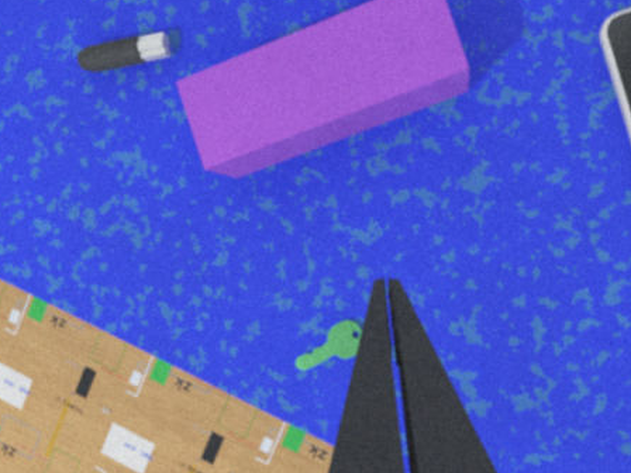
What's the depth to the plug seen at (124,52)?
~35.9 cm
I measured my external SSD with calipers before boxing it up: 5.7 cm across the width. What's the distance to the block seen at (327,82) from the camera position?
~30.1 cm
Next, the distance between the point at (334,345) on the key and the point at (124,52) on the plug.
~19.8 cm
